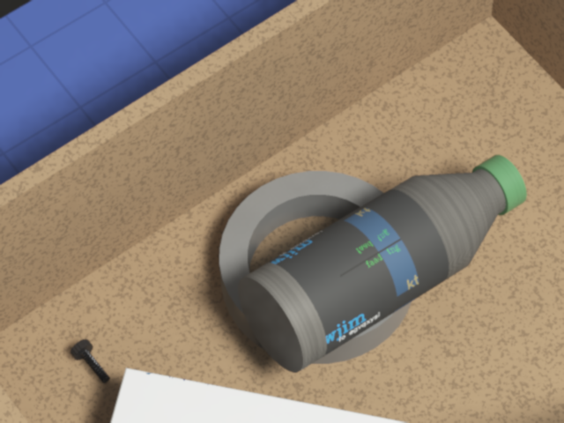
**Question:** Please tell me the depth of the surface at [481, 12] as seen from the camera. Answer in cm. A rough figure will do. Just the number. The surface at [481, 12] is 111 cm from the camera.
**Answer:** 111

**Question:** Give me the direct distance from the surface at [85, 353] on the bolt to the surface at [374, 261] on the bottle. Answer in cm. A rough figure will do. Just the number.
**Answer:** 15

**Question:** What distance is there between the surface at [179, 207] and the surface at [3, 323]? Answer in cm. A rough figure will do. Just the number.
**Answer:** 10

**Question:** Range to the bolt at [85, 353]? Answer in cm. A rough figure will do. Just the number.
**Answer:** 102

